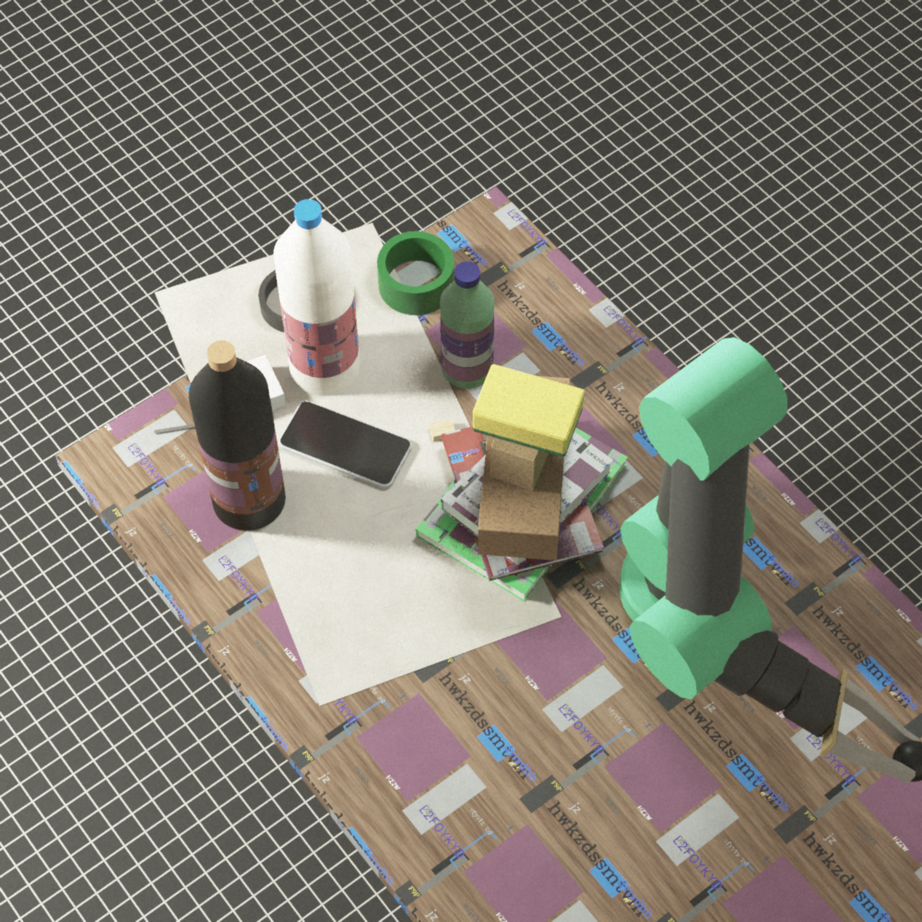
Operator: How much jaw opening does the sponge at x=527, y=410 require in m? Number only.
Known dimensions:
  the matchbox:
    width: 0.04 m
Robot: 0.08
